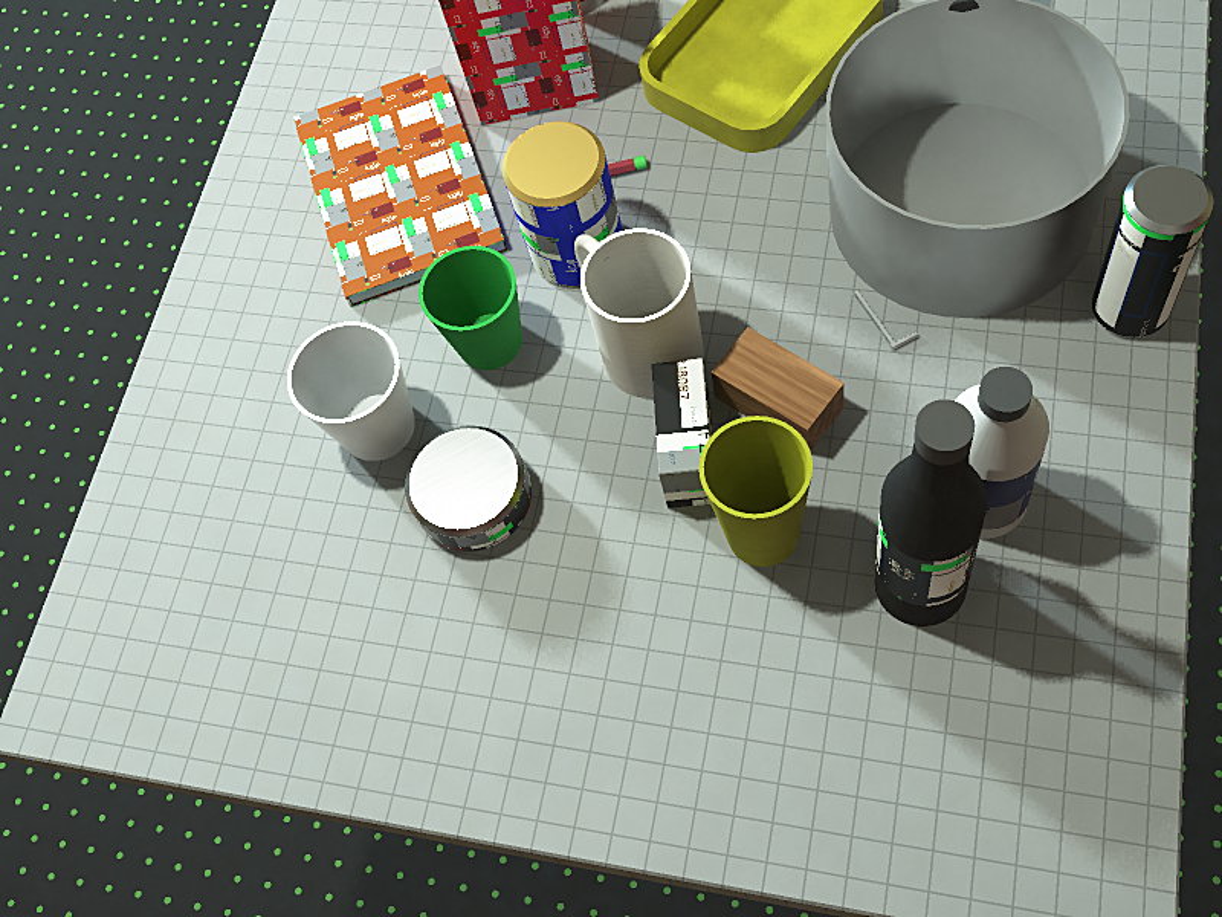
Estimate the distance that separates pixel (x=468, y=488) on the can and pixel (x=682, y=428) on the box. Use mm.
154
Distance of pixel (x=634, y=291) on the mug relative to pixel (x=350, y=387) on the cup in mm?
220
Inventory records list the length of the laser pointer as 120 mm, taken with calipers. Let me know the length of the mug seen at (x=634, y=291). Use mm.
101
